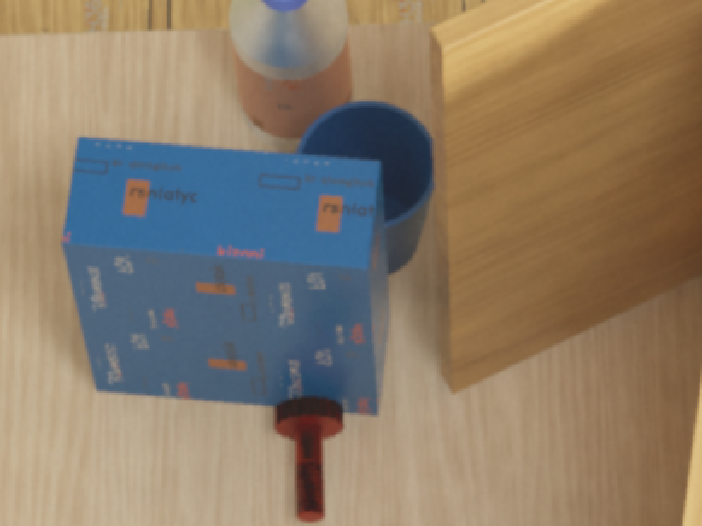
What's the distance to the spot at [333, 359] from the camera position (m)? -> It's about 2.18 m away.
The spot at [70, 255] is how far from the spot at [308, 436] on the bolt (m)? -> Around 0.2 m.
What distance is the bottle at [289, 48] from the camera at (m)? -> Roughly 2.21 m.
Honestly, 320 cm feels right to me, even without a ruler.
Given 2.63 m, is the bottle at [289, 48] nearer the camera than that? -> yes
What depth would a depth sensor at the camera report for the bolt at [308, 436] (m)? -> 2.21 m, roughly.
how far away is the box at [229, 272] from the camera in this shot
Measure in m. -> Close to 2.09 m.
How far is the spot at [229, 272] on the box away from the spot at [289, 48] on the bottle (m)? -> Around 0.18 m.
